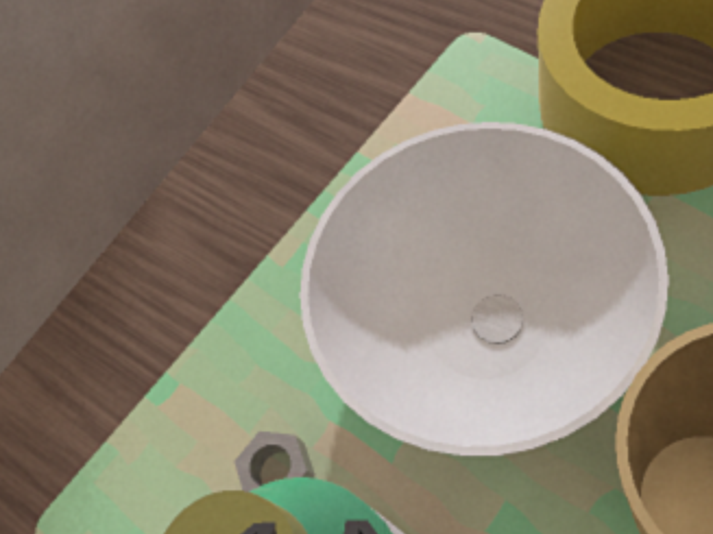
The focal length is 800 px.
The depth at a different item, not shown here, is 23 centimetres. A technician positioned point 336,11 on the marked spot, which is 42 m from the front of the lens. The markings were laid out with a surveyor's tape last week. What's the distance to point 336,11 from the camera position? About 42 centimetres, going by the photo. Is 42 m a typo?
